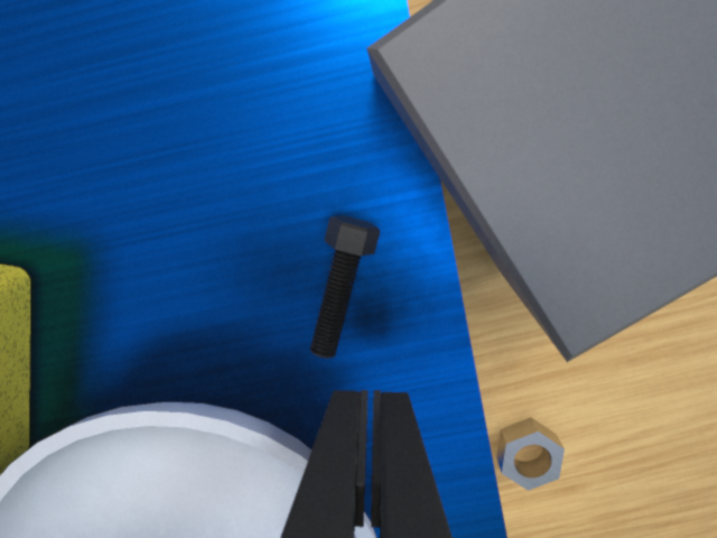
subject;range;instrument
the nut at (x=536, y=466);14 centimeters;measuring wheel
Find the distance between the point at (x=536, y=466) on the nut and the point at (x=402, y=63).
10.3 centimeters
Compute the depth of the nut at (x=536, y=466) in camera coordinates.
14 centimeters
